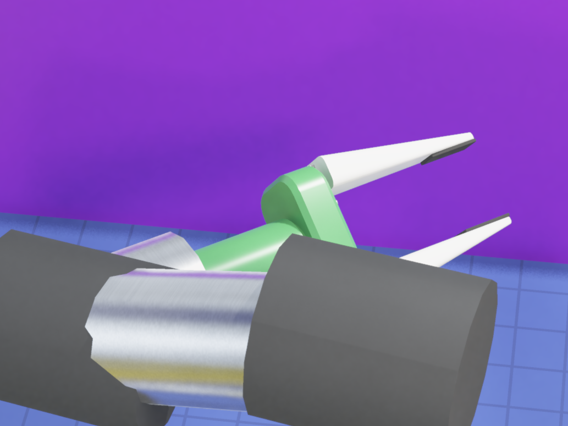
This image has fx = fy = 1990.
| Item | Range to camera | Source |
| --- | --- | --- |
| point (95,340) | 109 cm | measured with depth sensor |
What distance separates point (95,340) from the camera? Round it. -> 109 cm
